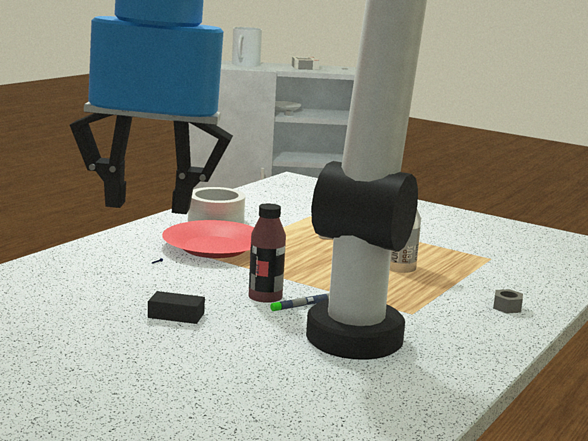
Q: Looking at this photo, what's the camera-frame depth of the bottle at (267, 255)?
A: ~127.4 centimeters
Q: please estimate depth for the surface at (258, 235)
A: ~127.3 centimeters
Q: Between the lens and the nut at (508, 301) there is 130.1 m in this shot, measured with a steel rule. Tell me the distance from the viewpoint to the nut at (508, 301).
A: It looks closer to 130.1 centimeters, so I'd double-check that 130.1 m.
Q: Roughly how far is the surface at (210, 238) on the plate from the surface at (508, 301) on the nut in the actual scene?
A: ~50.1 centimeters
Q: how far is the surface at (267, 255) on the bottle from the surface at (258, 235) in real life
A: ~3 centimeters
